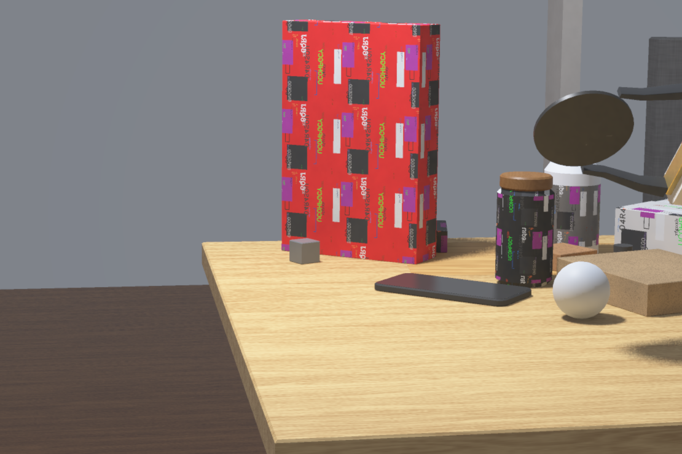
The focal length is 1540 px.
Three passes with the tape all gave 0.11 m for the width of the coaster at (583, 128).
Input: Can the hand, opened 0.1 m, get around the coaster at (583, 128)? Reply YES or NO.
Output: NO
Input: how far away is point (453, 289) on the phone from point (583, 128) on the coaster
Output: 0.36 m
